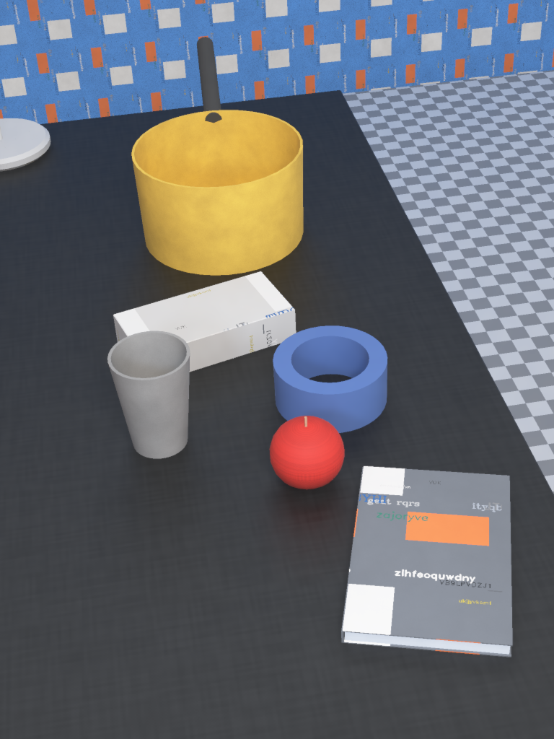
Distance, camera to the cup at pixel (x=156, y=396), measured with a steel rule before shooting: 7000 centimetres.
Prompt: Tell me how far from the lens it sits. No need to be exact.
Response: About 105 centimetres, going by the photo. Is 7000 centimetres a typo?

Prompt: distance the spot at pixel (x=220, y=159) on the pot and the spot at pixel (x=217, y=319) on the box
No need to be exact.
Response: 34 centimetres

